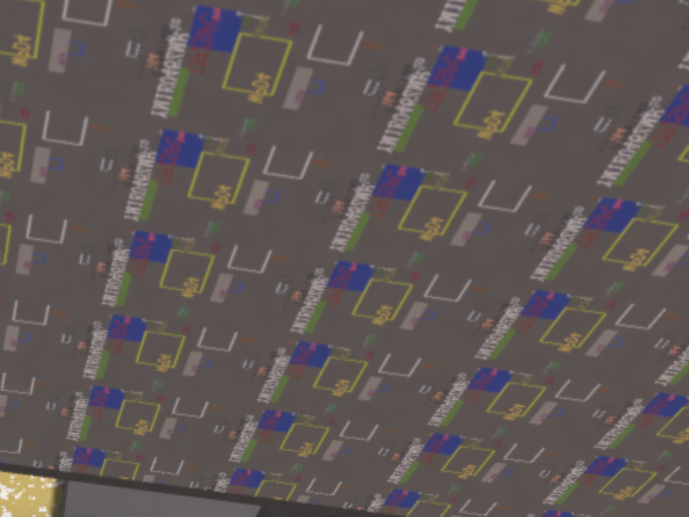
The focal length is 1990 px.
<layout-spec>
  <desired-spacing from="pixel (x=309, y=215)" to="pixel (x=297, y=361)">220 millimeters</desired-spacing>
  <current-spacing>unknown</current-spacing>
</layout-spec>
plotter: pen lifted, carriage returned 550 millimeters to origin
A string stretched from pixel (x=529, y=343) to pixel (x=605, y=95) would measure 143 millimeters.
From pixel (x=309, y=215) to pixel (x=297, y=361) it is 98 millimeters.
